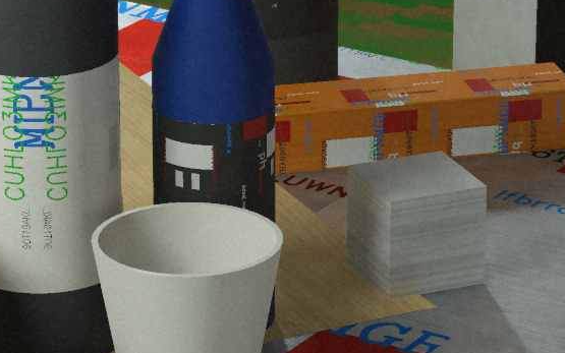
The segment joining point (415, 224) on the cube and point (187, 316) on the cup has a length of 0.18 metres.
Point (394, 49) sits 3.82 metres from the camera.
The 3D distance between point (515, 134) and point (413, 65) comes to 0.16 metres.
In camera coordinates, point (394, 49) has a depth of 3.82 metres.
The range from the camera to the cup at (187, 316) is 1.48 metres.
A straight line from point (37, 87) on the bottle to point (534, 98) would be 0.4 metres long.
